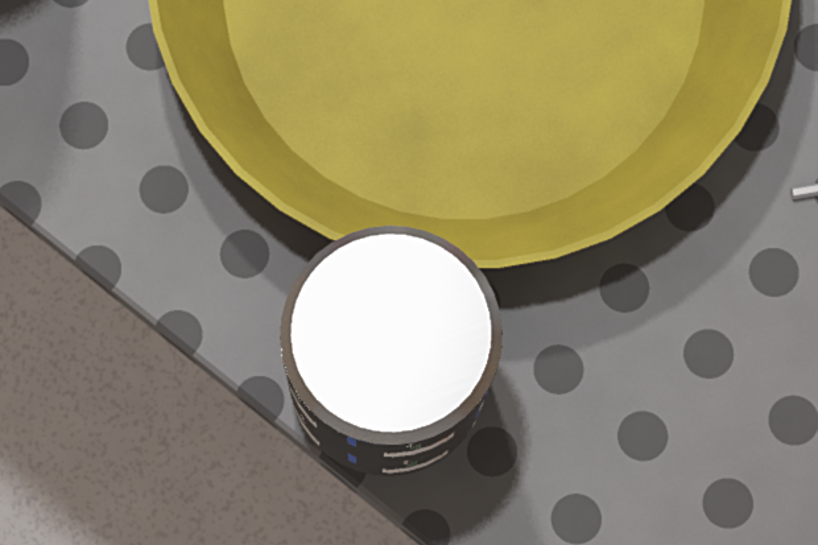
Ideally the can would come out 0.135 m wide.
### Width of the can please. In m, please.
0.073 m.

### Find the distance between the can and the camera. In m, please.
0.749 m.

